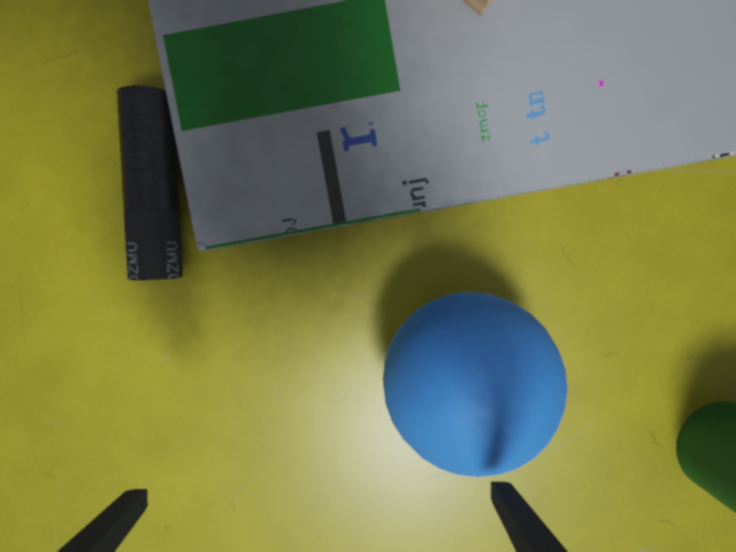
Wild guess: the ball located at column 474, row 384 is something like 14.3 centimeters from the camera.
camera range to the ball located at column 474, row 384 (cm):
12.7
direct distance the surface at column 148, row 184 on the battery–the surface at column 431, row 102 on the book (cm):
9.9
